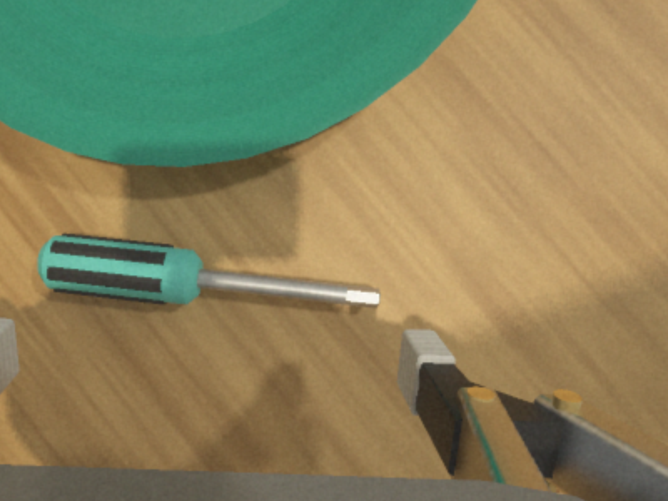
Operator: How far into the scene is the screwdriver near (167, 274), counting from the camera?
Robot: The screwdriver near (167, 274) sits 17 cm from the camera.
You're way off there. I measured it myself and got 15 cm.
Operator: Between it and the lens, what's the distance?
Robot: The distance between the lens and the screwdriver near (167, 274) is 15 cm.
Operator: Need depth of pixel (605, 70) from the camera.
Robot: The z-distance from the camera to pixel (605, 70) is 17 cm.
